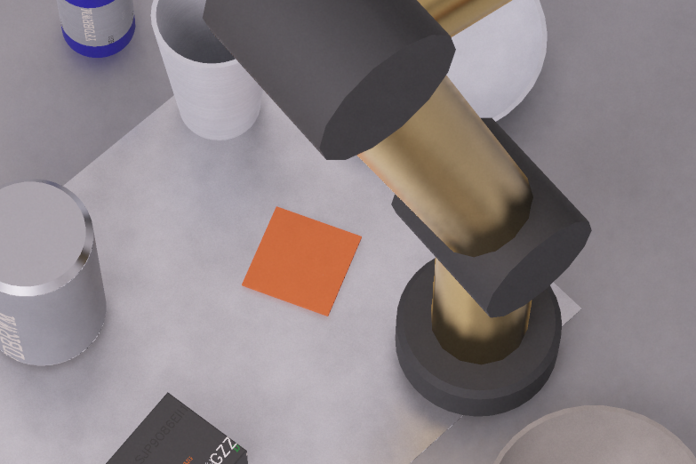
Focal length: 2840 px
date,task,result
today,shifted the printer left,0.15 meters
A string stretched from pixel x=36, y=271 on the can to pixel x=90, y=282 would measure 0.043 meters.
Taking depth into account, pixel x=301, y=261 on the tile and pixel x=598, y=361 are 0.189 meters apart.
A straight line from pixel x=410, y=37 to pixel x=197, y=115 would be 0.564 meters long.
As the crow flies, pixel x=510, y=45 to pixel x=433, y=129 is 0.482 meters.
